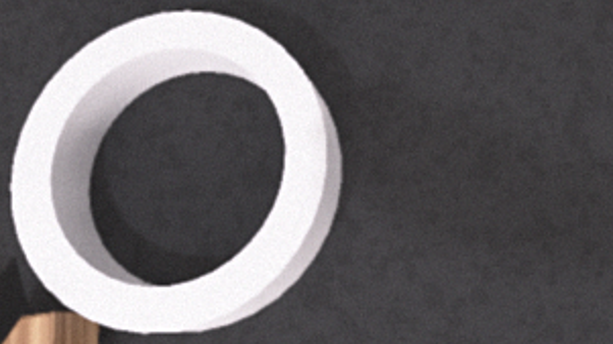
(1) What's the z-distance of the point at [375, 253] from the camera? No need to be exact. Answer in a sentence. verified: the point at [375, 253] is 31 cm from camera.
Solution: I'll go with the given 31 cm.
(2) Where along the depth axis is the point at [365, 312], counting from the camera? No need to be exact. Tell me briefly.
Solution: 31 cm from the camera.
